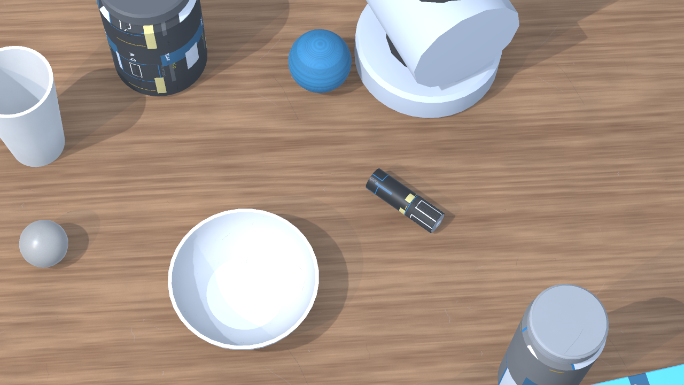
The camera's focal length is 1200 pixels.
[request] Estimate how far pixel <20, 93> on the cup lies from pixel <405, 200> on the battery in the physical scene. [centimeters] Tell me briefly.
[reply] Straight line: 34.3 cm.
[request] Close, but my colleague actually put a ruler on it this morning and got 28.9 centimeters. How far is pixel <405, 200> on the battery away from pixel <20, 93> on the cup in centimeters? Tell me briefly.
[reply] Using the given value, 28.9 cm.
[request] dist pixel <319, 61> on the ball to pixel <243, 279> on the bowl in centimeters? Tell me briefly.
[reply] Straight line: 17 cm.
